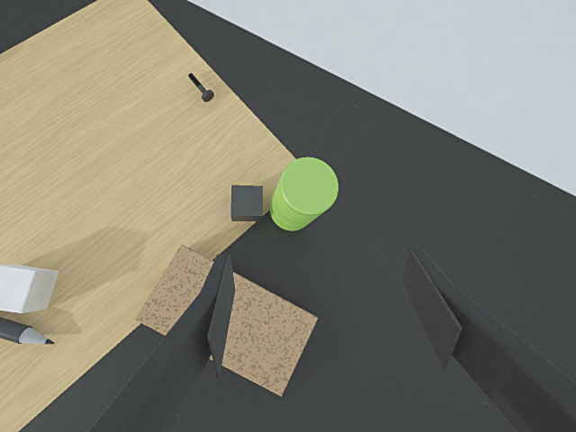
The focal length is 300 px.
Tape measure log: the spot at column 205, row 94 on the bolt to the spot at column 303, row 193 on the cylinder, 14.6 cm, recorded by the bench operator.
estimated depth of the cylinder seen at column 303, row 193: 20 cm
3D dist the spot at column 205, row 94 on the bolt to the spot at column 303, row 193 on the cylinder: 14.6 cm
